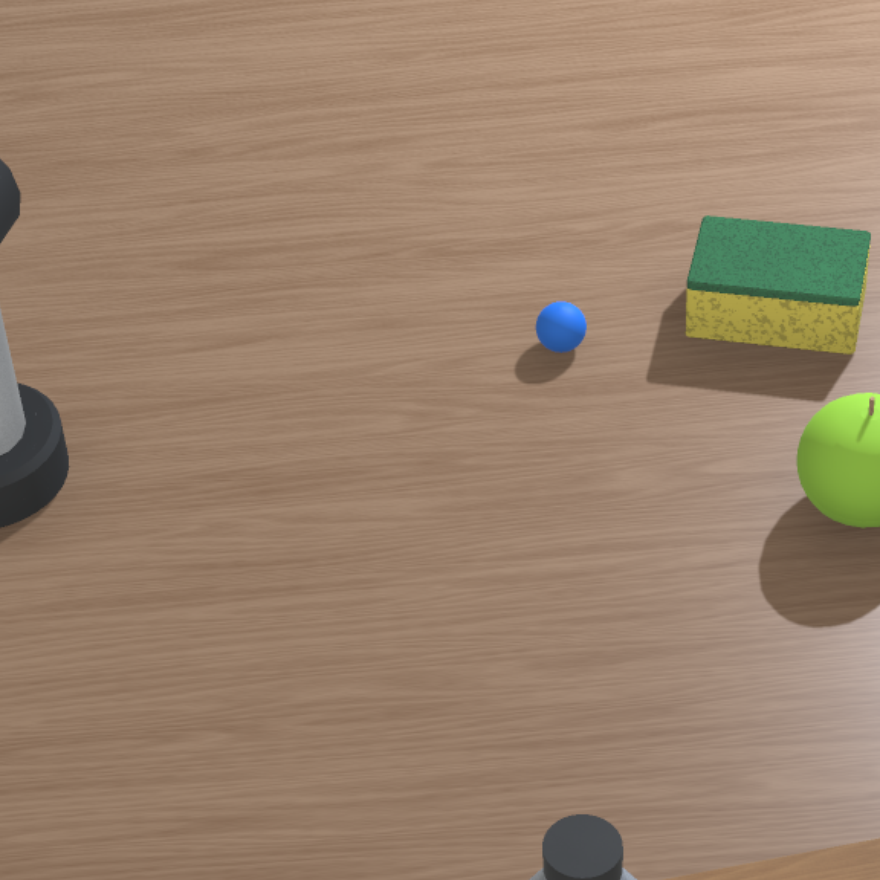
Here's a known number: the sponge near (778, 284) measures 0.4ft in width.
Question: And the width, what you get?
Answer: 0.4ft, going by the figure you gave.

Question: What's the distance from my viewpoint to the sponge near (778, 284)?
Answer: That's 5.7ft.

